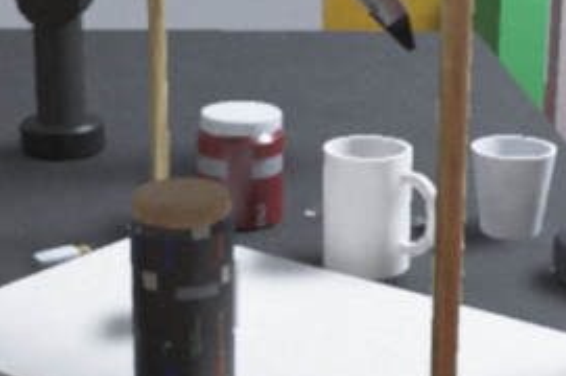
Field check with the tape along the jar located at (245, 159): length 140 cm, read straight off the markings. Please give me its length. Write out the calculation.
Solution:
140 cm can't be right, so I'll go by the picture.
Depth ≈ 109.5 cm
Edge pixels: (240, 103), (240, 230)
Apparent size = 230 − 103 = 127 px
Focal length ≈ 1240 px
True size = depth × apparent size ÷ focal length = 109.5 × 127 ÷ 1240 = 11.2 cm
